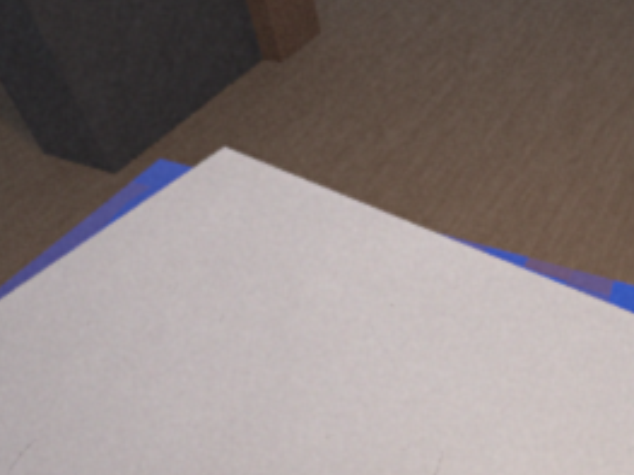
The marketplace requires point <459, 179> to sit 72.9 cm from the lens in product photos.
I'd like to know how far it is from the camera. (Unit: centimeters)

About 153.5 cm.

